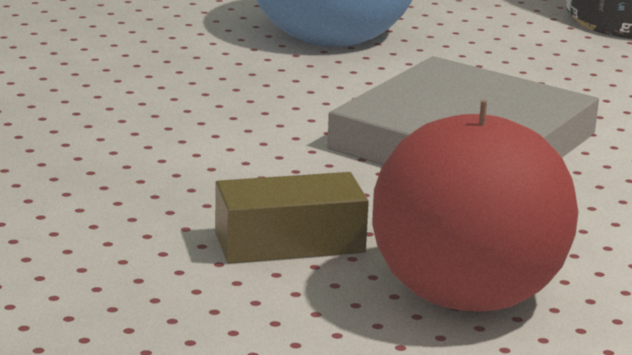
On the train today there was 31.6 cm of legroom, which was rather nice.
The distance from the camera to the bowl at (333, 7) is 86.7 cm.
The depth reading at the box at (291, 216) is 64.9 cm.
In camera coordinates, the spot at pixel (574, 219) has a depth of 60.2 cm.
